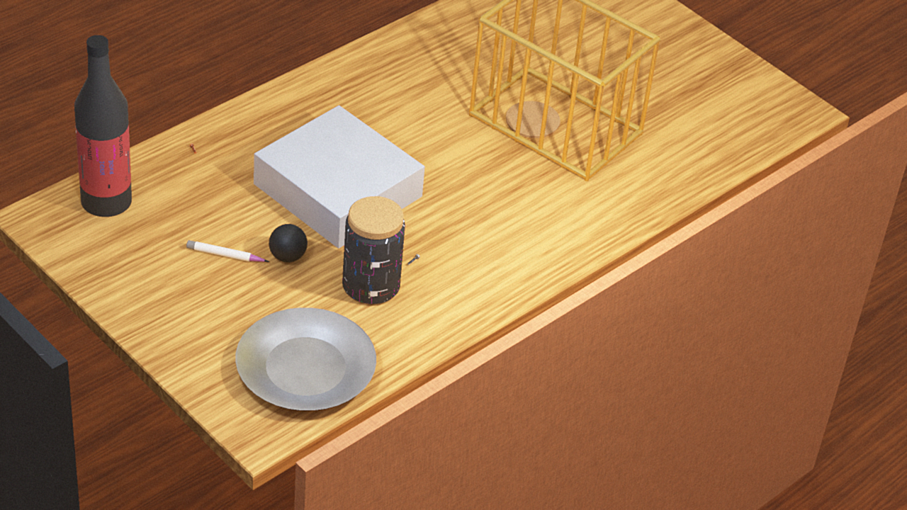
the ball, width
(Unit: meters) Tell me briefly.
My estimate is 0.06m.
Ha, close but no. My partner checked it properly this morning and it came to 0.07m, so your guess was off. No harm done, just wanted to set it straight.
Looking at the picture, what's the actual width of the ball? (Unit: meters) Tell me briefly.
Using the given value, 0.07m.
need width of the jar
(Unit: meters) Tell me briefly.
0.1m
